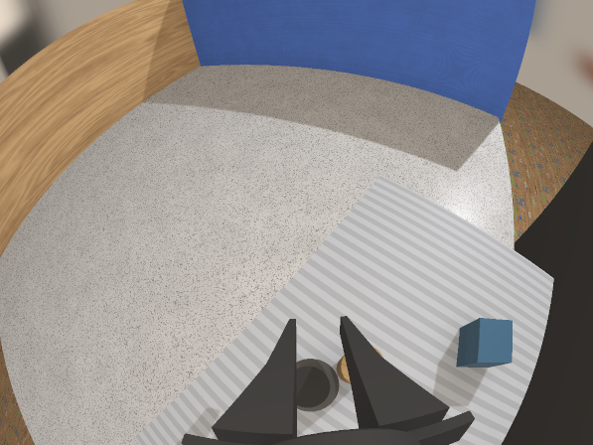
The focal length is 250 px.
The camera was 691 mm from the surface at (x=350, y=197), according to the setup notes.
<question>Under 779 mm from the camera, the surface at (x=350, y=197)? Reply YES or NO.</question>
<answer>YES</answer>
